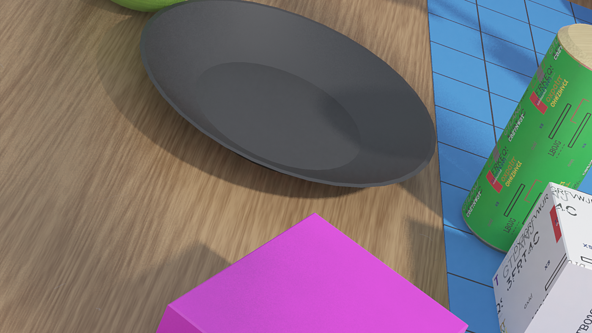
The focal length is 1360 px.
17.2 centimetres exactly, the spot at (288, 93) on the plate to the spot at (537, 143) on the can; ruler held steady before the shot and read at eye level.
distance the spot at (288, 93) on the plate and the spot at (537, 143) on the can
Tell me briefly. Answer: No need to estimate: it's 17.2 centimetres.
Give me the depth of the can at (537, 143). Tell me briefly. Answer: It's 75.6 centimetres away.
